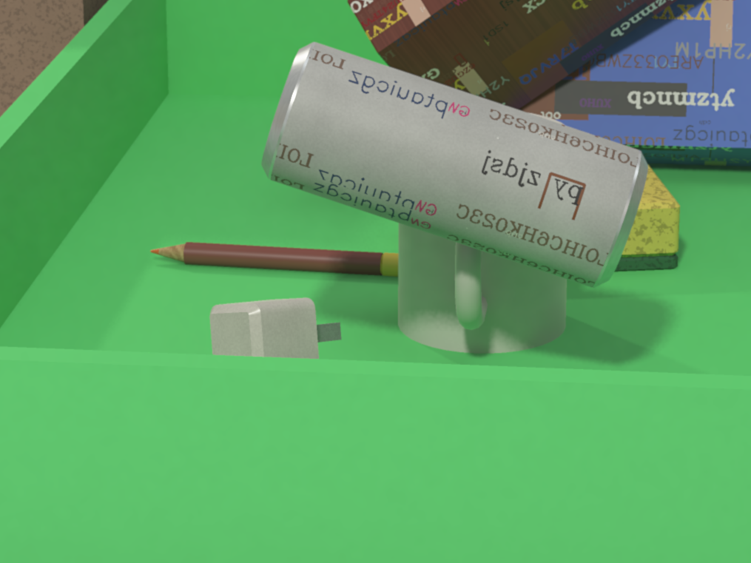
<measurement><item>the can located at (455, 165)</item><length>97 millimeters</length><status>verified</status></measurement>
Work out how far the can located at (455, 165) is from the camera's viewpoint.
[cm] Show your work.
Physical size = 9.7 cm (from the question)
Edge pixels: (277, 106), (632, 224)
Size in pixels = √((632 - 277)² + (224 - 106)²) = 374 px
Focal length ≈ 2550 px
Depth = focal length × physical size / size in pixels = 2550 × 9.7 / 374 = 66.1 cm
